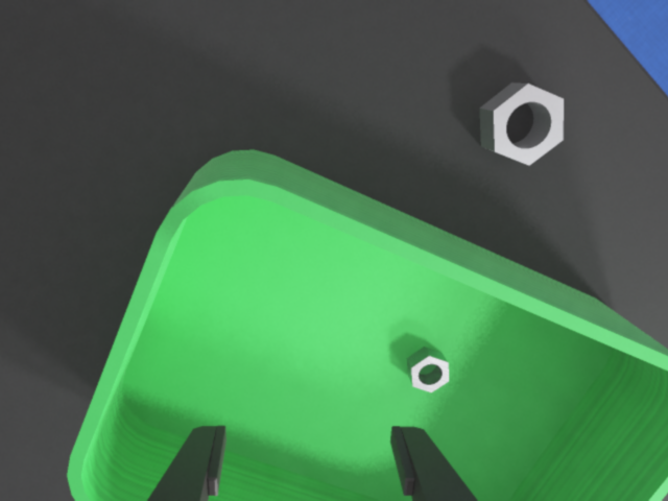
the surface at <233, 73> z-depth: 0.189 meters.
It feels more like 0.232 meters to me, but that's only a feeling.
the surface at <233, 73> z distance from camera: 0.189 meters.
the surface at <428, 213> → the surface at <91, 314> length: 0.147 meters.
